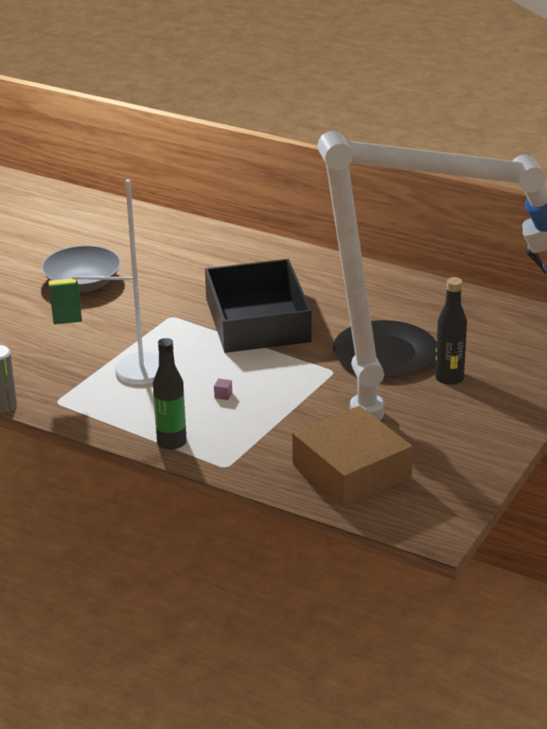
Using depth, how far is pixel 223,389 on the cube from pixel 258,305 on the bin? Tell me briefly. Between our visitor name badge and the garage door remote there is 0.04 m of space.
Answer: roughly 0.38 m
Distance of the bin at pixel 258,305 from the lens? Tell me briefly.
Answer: About 3.59 m.
